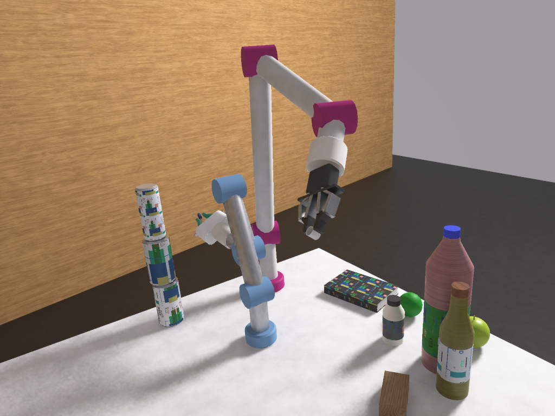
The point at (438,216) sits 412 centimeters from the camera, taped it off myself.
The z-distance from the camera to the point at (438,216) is 412 centimeters.
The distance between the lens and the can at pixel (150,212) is 100 centimeters.
